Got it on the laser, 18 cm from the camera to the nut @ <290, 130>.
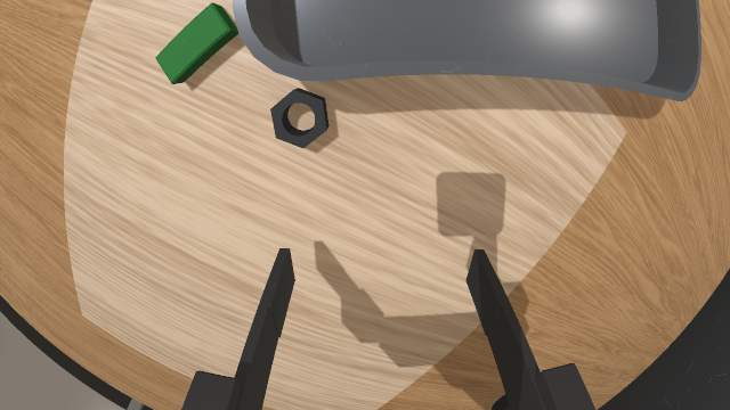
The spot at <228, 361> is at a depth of 30.5 cm.
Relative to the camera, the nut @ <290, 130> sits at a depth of 18 cm.
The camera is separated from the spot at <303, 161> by 20.1 cm.
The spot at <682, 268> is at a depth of 28.8 cm.
